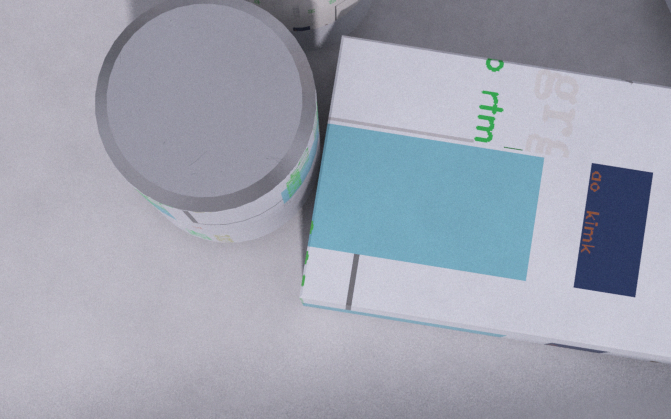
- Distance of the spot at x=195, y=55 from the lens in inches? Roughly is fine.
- Seen from the camera, the spot at x=195, y=55 lies at a depth of 20 inches.
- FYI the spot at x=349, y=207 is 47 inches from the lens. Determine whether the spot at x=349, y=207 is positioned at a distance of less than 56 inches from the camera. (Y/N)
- Y
